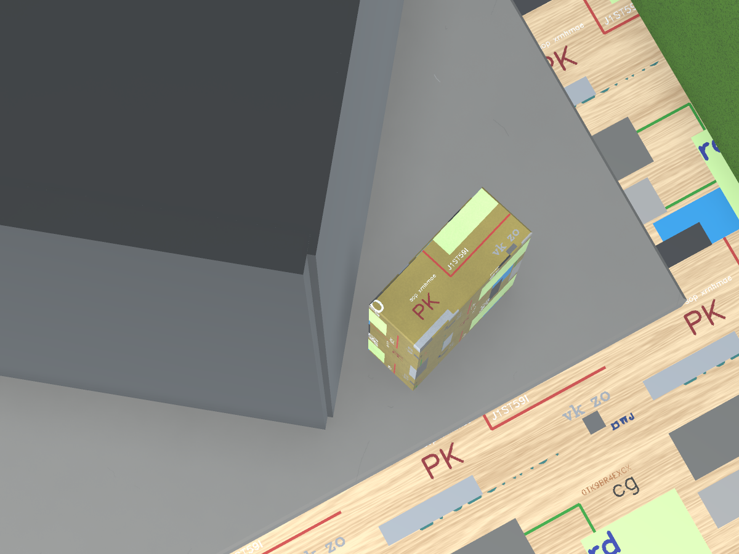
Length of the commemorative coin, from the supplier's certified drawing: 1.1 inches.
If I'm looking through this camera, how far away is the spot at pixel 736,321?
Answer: Close to 81.2 inches.
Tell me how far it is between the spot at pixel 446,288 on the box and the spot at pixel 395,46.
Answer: Around 9.9 inches, point to point.
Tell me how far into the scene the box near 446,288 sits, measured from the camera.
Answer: The box near 446,288 sits about 49.1 inches away.
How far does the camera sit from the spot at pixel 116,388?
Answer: Approximately 54.1 inches.
